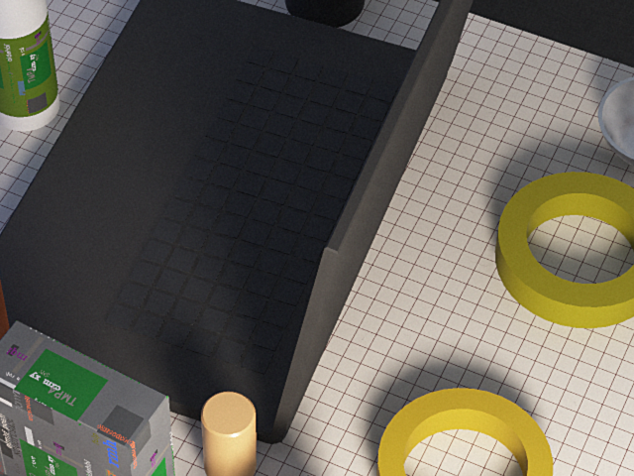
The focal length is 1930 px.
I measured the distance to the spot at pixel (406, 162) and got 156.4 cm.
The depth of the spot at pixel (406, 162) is 156.4 cm.
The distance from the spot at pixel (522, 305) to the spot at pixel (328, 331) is 16.6 cm.
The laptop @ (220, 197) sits 154.3 cm from the camera.
